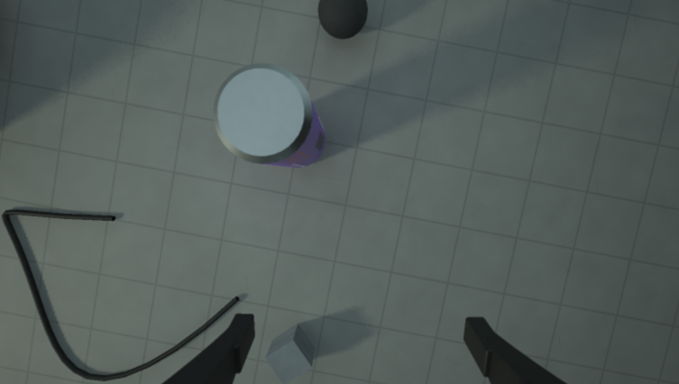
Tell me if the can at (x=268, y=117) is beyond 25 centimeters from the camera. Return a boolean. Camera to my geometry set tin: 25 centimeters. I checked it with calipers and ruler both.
False

